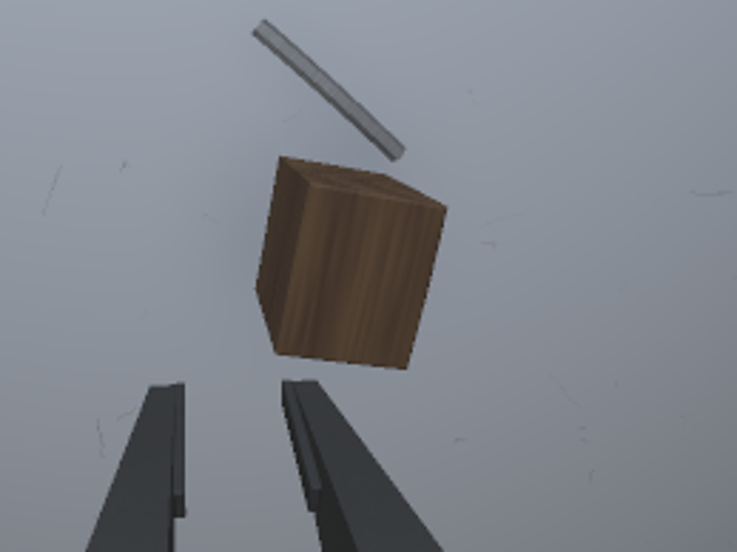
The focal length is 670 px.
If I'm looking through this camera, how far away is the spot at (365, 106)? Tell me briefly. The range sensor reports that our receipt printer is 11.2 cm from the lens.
22.2 cm from the camera.
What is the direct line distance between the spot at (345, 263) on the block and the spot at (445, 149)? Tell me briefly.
Looks like 8 cm.
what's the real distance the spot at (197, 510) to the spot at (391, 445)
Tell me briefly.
It's about 8.2 cm.
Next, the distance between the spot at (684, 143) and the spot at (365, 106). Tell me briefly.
They're about 14 cm apart.
